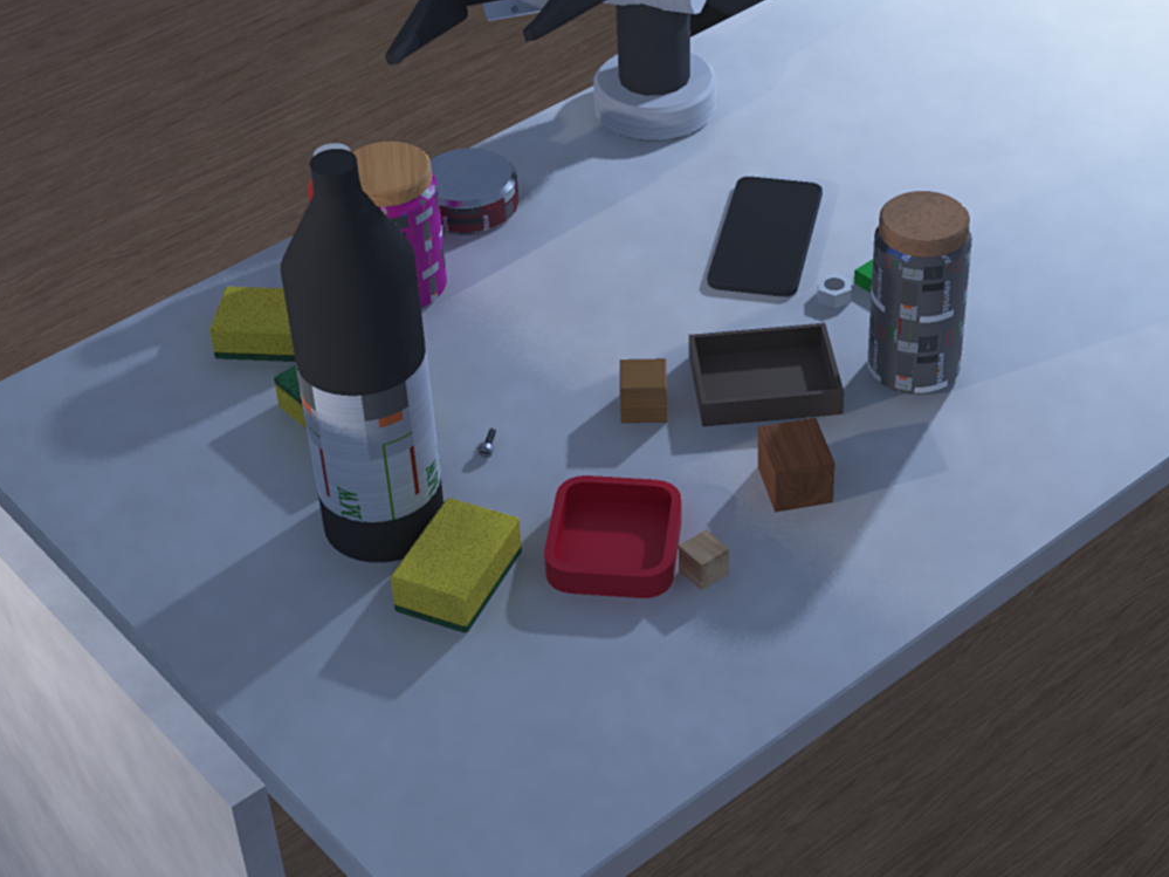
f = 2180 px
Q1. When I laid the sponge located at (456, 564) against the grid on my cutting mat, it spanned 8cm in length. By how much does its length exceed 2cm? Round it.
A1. 6cm

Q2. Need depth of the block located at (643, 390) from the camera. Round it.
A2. 141cm

